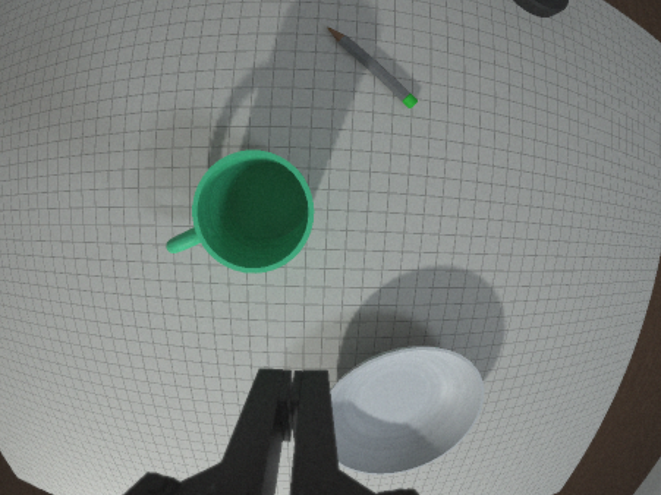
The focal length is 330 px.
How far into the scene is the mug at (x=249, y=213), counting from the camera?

about 252 mm

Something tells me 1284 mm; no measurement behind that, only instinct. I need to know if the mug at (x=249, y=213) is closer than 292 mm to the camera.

yes

